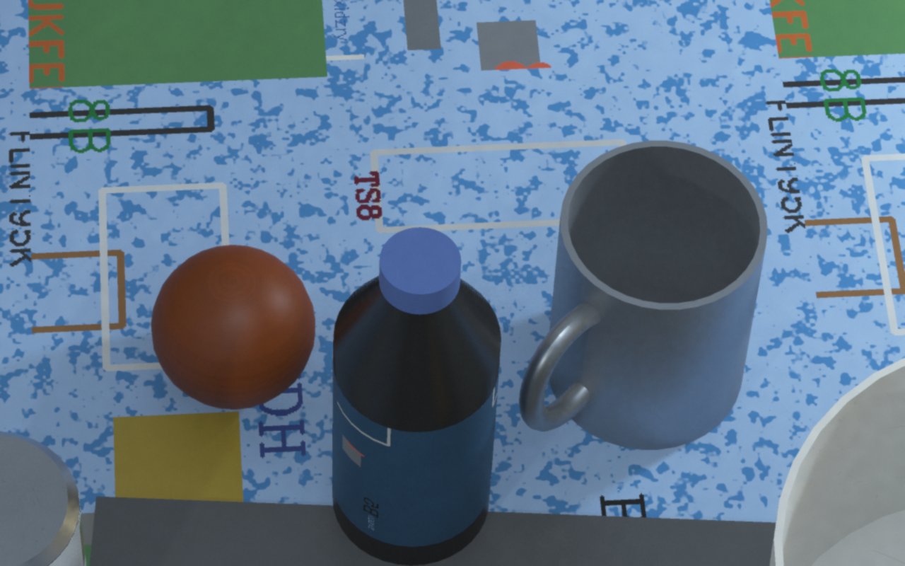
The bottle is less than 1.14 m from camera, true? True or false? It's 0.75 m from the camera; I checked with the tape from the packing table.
True.
